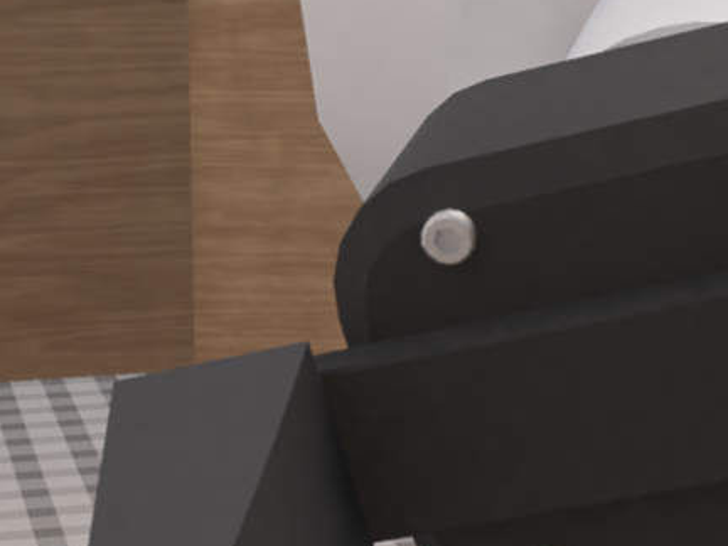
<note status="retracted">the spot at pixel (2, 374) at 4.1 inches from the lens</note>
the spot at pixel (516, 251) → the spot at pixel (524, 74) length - 1.4 inches
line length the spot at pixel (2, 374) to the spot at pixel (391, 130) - 109.1 inches
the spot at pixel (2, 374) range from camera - 120.2 inches
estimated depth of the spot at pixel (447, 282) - 7.5 inches
